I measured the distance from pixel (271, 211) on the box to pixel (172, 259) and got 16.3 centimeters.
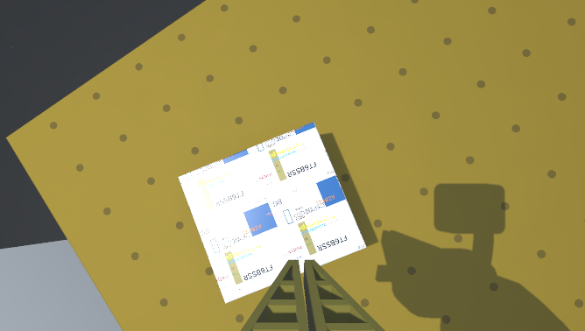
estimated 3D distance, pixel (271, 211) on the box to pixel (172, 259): 16.3 centimeters.
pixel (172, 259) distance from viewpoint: 40.9 centimeters.
